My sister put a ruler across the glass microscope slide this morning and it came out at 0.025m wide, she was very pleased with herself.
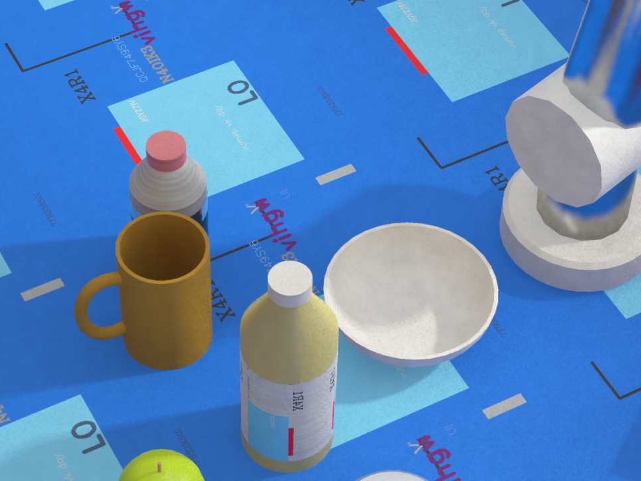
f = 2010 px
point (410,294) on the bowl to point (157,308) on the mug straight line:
0.22m
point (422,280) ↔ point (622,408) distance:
0.19m
